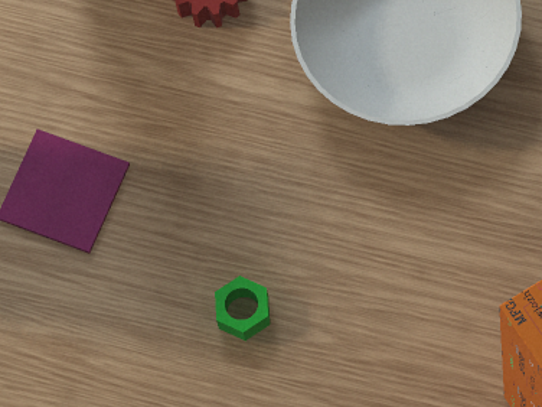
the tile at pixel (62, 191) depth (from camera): 2.3 meters
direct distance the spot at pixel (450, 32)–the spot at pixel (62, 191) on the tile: 0.27 meters
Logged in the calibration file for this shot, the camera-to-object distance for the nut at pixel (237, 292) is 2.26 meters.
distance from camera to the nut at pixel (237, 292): 2.26 meters
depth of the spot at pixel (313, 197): 2.29 meters
